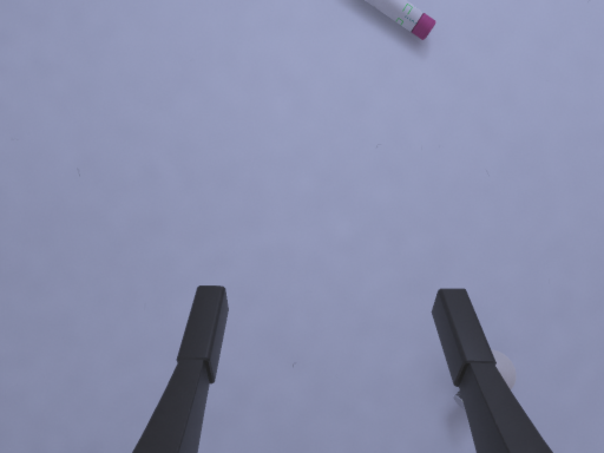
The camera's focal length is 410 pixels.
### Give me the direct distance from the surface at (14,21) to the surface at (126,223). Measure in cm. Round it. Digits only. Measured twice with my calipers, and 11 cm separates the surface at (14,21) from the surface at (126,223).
11

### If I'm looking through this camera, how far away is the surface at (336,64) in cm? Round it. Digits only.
22

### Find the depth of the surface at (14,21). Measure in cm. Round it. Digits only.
19

